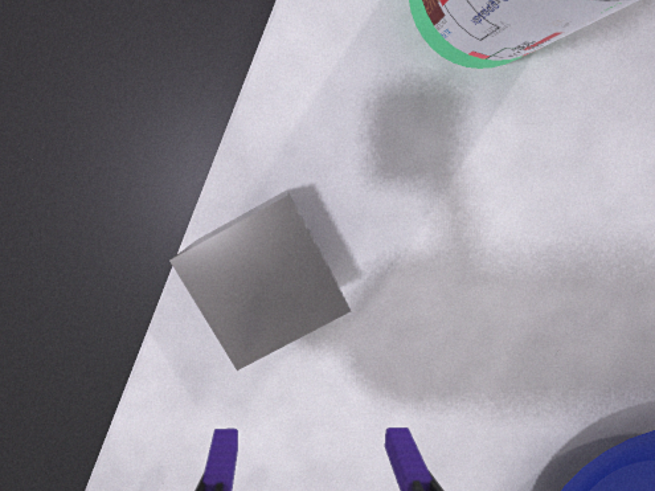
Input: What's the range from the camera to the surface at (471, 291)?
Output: 217 millimetres
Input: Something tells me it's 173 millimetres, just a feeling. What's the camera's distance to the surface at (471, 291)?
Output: 217 millimetres
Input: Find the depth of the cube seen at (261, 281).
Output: 155 millimetres
